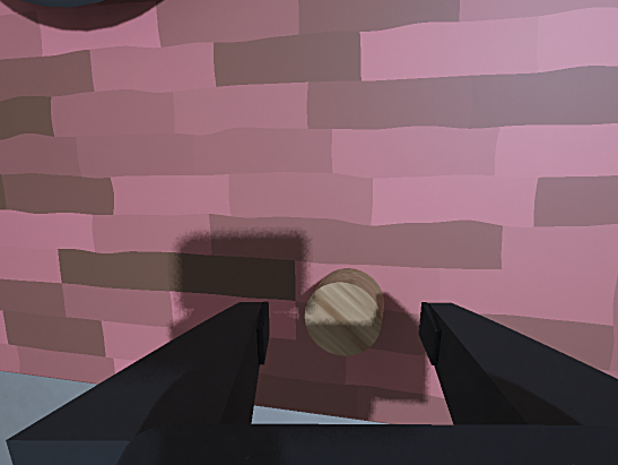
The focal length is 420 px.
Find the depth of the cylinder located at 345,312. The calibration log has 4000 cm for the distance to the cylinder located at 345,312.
I think there's been a mix-up: it looks like 17.5 cm, not 4000 cm.

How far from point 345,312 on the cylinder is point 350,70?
10.2 cm.

